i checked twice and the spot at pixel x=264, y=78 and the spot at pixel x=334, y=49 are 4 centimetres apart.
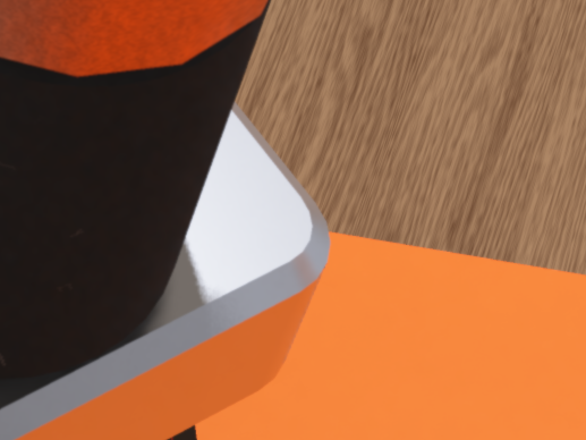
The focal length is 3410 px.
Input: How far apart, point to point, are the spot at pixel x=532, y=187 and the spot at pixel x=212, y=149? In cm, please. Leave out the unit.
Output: 134
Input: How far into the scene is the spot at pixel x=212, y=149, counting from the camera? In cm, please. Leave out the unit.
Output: 32
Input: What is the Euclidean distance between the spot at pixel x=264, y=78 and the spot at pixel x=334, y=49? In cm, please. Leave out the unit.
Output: 4
